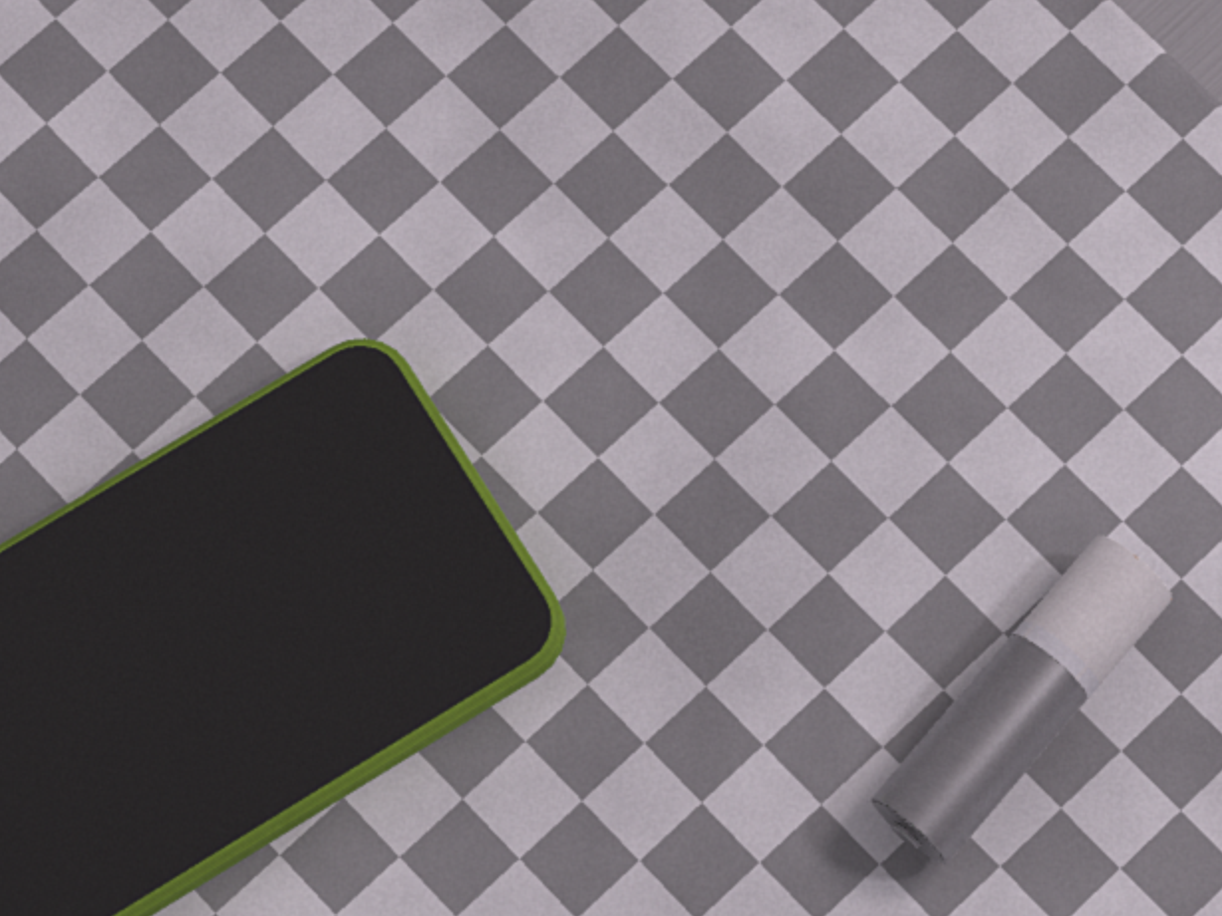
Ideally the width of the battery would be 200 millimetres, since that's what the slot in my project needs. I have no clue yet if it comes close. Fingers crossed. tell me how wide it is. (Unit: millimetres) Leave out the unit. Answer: 18
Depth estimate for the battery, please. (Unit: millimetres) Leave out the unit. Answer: 740
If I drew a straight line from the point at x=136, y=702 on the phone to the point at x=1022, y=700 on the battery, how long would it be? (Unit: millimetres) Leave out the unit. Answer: 163
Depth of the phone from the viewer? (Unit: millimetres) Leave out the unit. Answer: 752
